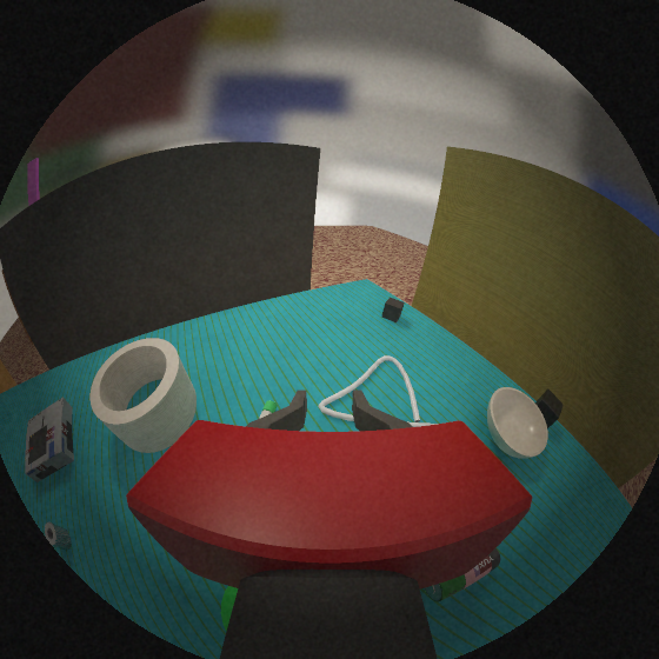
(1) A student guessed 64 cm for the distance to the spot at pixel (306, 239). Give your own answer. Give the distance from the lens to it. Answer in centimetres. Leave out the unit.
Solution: 58
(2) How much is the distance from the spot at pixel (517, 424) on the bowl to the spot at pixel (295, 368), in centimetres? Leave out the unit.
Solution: 26
